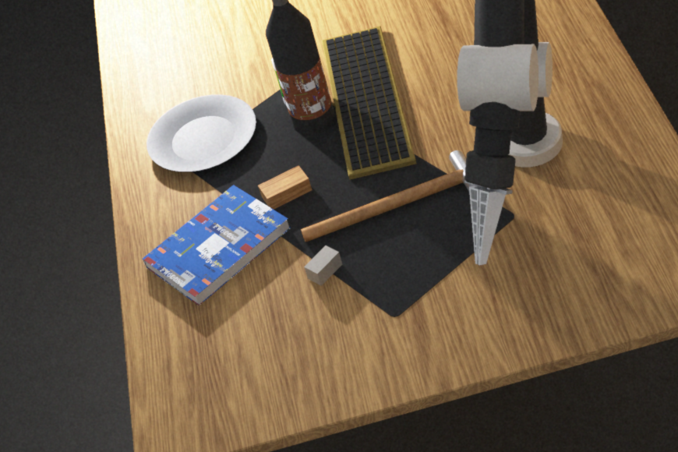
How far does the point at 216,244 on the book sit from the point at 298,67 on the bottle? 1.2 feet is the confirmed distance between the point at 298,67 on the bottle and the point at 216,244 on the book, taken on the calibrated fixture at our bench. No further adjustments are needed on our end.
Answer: 1.2 feet
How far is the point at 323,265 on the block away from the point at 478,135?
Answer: about 1.5 feet
